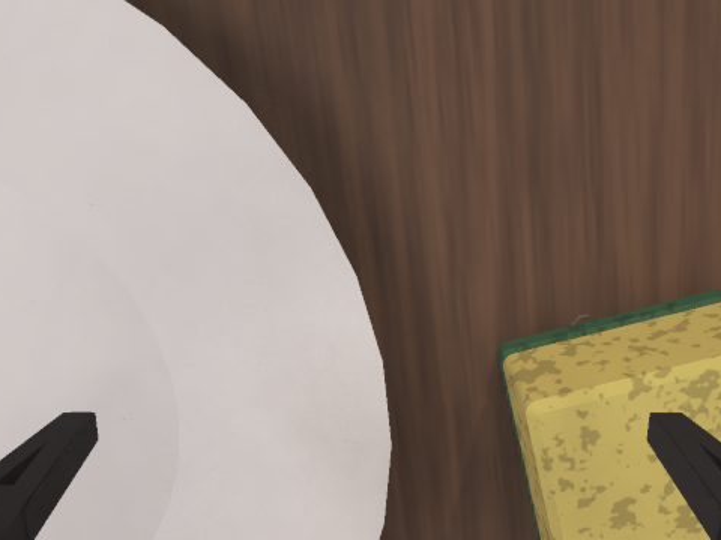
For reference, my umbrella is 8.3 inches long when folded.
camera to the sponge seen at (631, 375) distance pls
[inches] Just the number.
6.3
